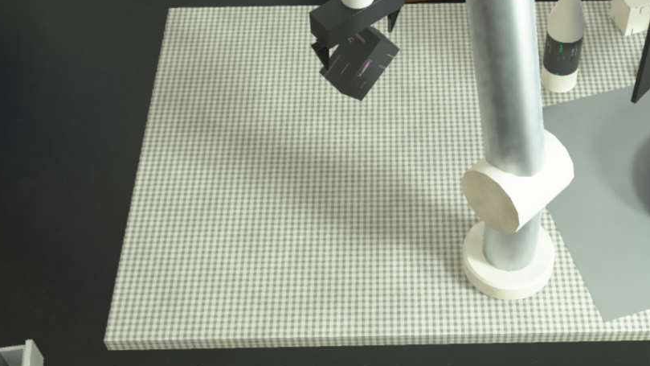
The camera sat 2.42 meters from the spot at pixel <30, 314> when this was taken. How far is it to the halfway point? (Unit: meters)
1.21 meters
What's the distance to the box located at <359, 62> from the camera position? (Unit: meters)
1.42 meters
